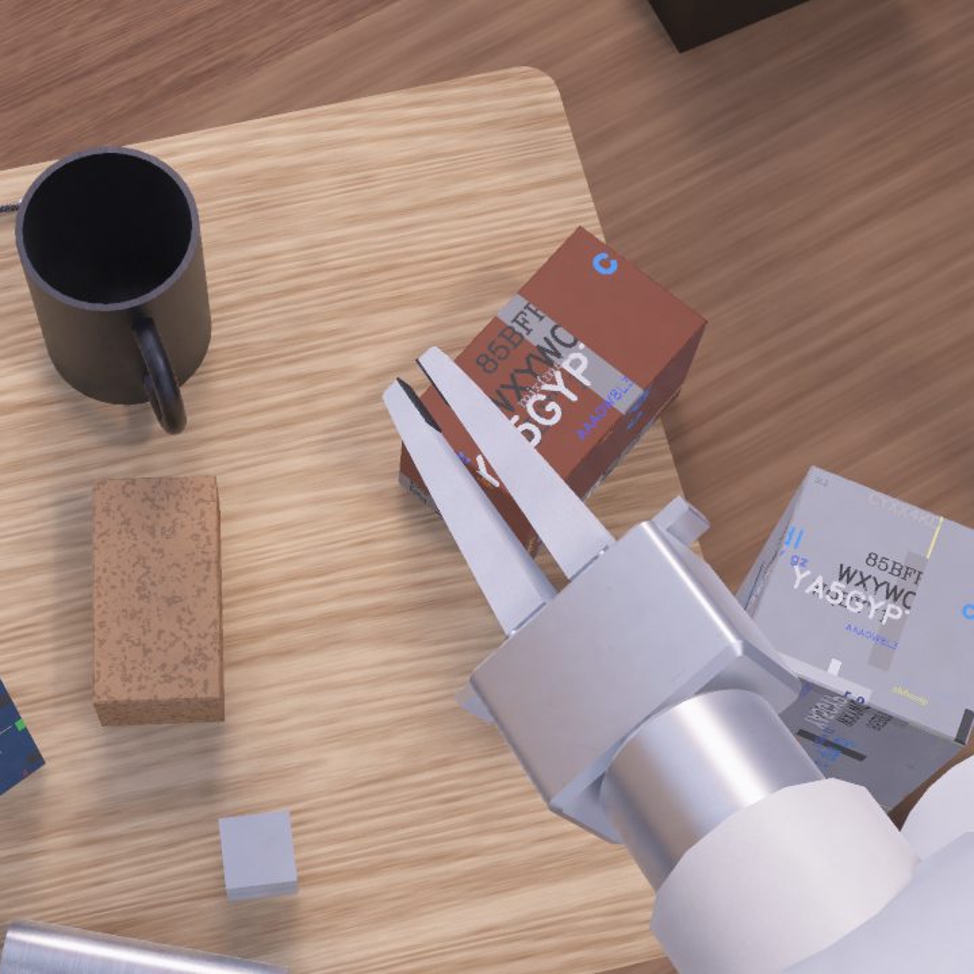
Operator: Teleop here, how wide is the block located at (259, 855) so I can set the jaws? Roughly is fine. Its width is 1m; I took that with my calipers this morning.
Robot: 1m can't be right. It looks like about 0.03m.
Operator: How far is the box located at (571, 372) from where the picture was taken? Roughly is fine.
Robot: Roughly 0.85m
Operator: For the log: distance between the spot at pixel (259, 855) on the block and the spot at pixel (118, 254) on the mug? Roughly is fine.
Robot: Roughly 0.28m
